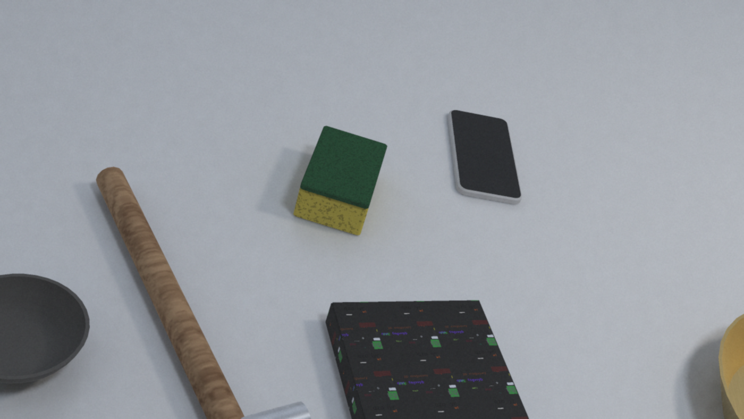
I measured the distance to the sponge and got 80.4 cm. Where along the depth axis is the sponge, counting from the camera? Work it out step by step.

Depth ~ 80.4 cm (from the question)
Answer: 80.4 cm
